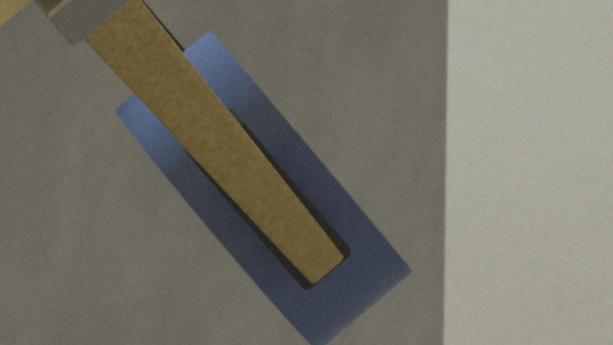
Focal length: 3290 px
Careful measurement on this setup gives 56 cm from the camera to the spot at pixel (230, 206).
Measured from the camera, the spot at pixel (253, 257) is 56 cm away.
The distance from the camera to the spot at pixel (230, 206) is 56 cm.
